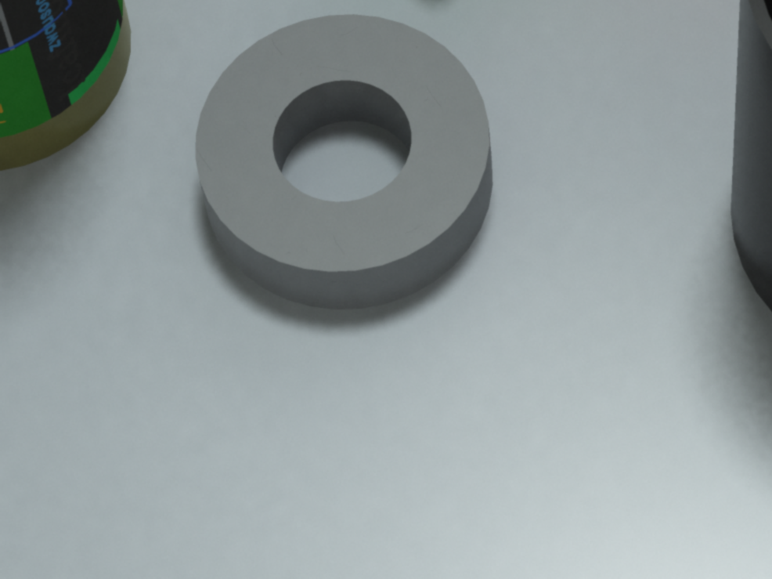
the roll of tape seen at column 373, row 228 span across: 7 centimeters
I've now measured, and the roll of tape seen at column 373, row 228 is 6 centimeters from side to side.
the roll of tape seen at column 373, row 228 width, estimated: 6 centimeters
